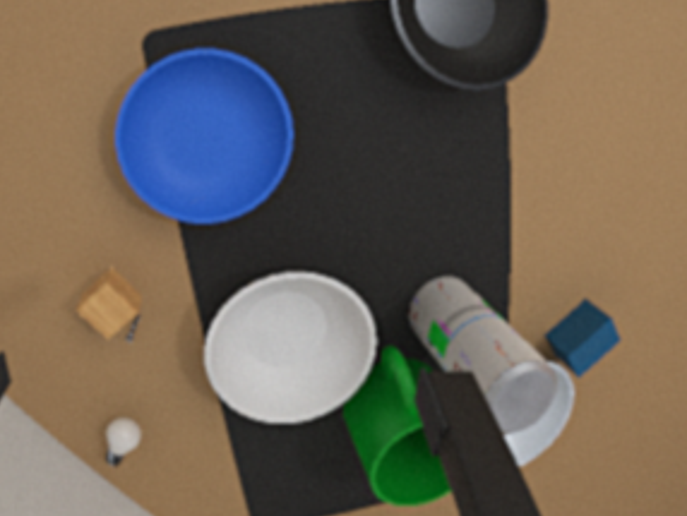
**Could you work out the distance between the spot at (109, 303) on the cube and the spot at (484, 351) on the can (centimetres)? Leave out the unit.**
23.8

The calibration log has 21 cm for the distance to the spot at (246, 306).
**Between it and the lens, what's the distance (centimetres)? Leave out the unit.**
21

